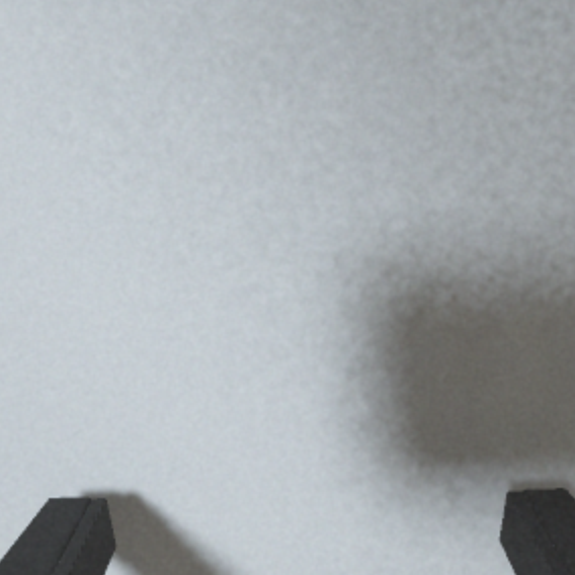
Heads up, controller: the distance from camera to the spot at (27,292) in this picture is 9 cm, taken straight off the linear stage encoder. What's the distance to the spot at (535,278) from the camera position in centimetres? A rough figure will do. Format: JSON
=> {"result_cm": 9}
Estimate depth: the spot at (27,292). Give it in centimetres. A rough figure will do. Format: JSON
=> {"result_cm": 9}
